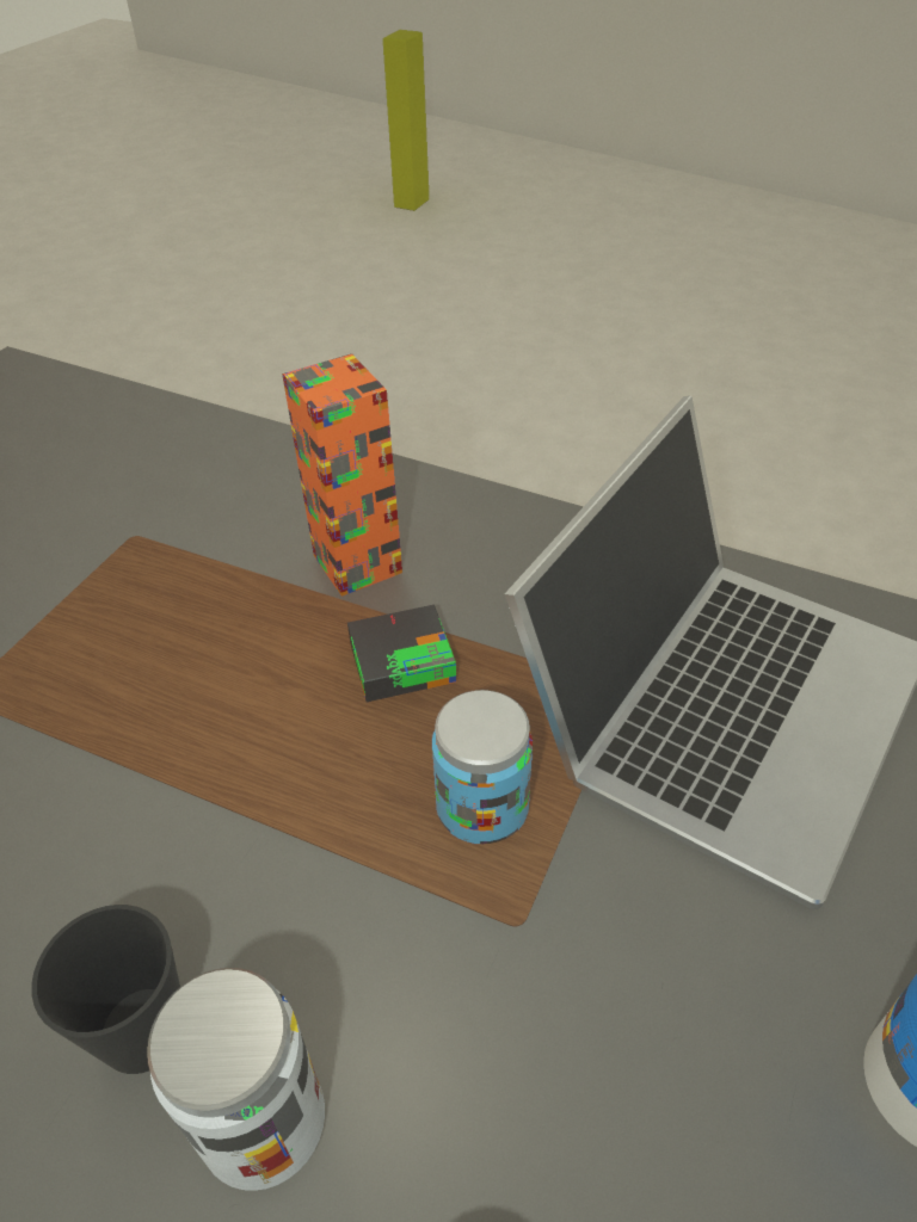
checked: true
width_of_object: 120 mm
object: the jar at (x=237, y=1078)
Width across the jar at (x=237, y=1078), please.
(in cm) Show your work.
Actual span ≈ 12.0 cm (from the question)
So the width is 12.0 cm.
